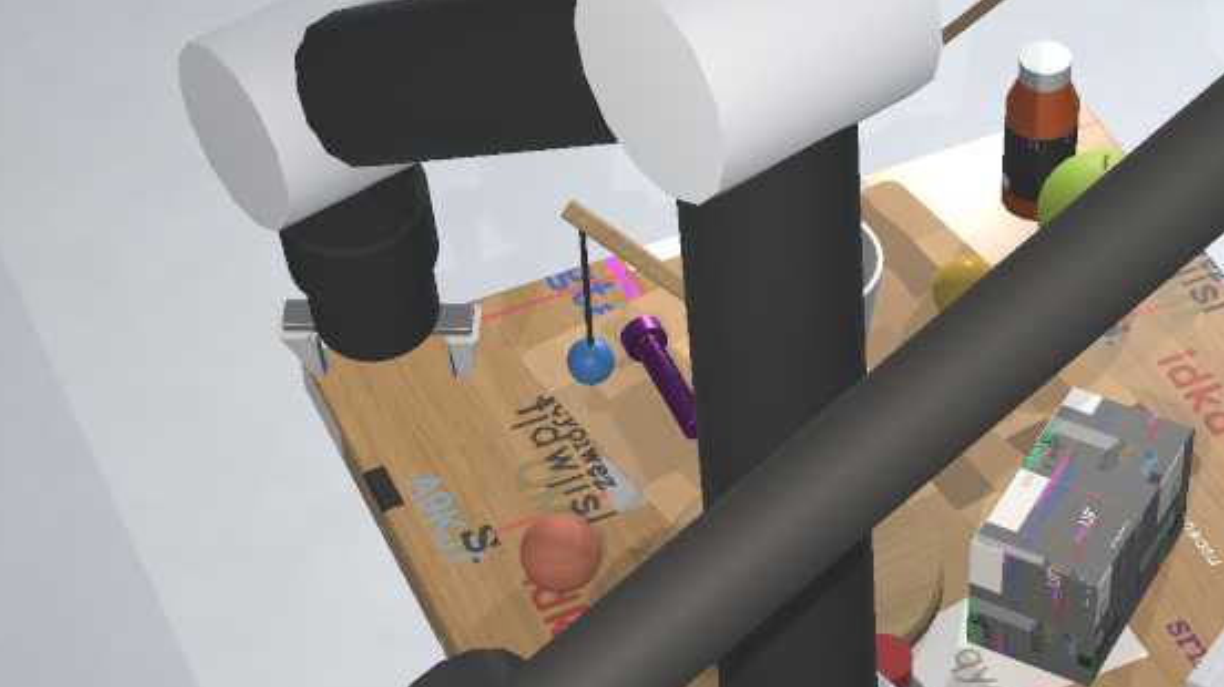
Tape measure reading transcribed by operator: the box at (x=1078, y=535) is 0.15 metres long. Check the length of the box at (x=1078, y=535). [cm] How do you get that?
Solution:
Real span = 15.0 cm (your figure)
There's nothing to calculate: the length is 15.0 cm.
